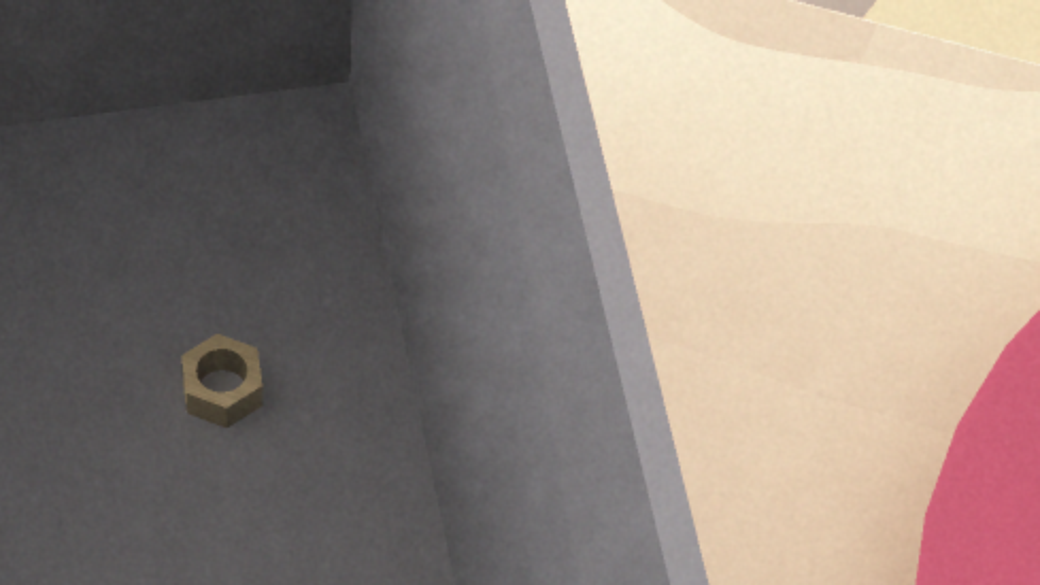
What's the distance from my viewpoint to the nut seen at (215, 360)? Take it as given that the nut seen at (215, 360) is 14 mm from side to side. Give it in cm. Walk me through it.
Actual size = 1.4 cm (as stated)
Endpoints: (183, 384), (259, 377)
Apparent size = sqrt((259 - 183)**2 + (384 - 377)**2) = 76 px
Focal length ~ 3860 px
Distance from the camera = focal length * actual size / apparent size = 3860 * 1.4 / 76 = 71.1 cm
